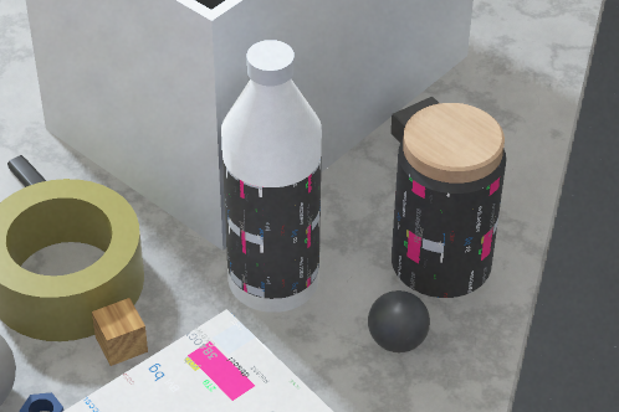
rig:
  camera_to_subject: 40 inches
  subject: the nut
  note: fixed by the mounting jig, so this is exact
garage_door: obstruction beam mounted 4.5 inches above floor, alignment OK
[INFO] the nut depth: 40 inches
